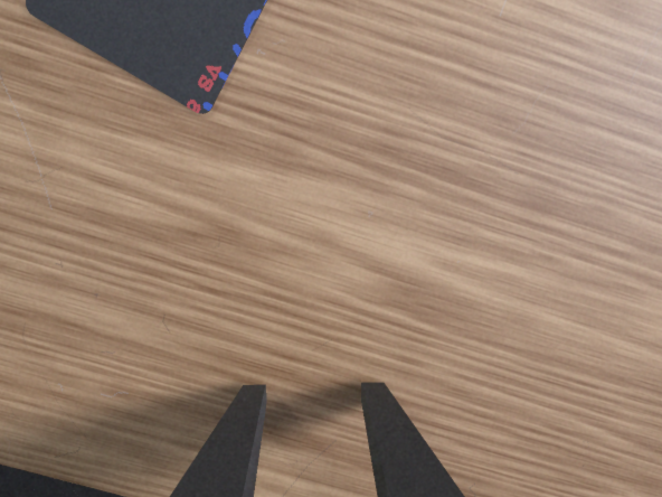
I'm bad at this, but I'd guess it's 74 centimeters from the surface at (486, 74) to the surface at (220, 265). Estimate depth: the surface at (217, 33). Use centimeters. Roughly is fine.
Close to 13 centimeters.
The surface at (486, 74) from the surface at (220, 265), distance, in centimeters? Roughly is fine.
It comes to 9 centimeters.
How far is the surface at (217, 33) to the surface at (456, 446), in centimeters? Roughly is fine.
My estimate is 14 centimeters.
